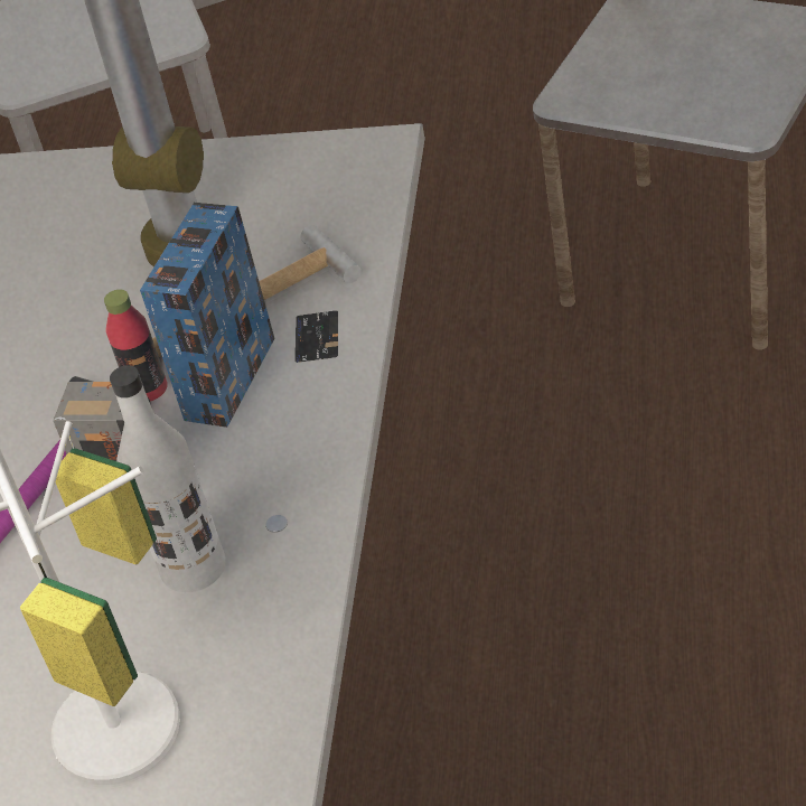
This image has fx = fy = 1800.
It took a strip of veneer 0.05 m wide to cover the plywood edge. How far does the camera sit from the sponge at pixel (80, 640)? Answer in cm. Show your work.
Physical size ≈ 12.2 cm
Opposite edges: (51, 579), (110, 705)
Apparent size = √((110 − 51)² + (705 − 579)²) = 139 px
Depth = focal length × physical size / apparent size = 1800 × 12.2 / 139 = 158.0 cm
